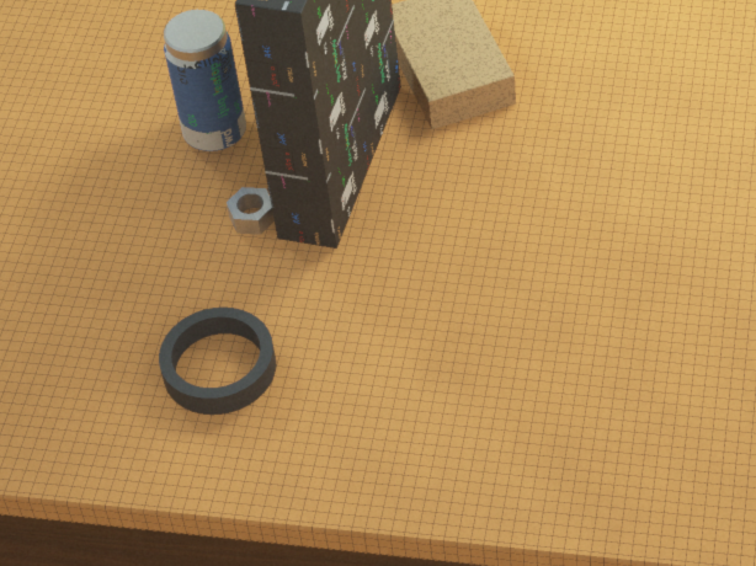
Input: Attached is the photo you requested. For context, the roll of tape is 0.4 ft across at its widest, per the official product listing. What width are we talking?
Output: 0.4 ft
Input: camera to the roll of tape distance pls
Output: 7.3 ft
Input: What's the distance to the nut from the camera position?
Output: 8 ft
